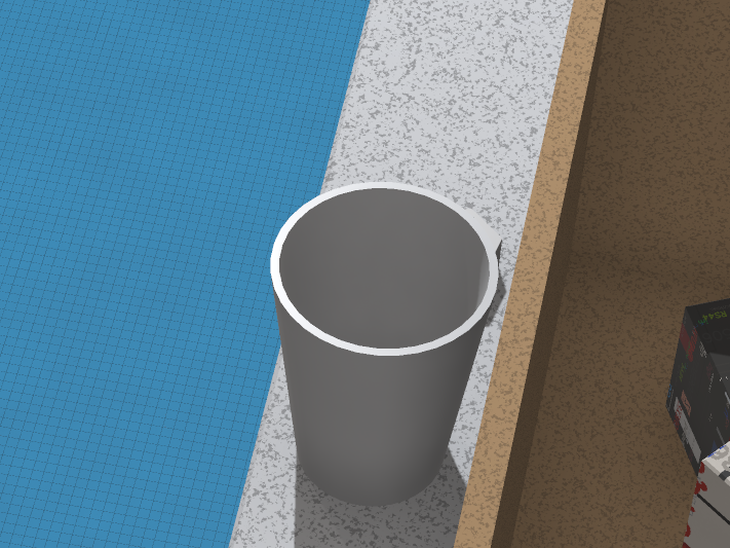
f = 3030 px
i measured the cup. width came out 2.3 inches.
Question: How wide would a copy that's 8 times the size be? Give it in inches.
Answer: It works out to 18.4 inches.

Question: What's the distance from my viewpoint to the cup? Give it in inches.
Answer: Depth: 35 inches.

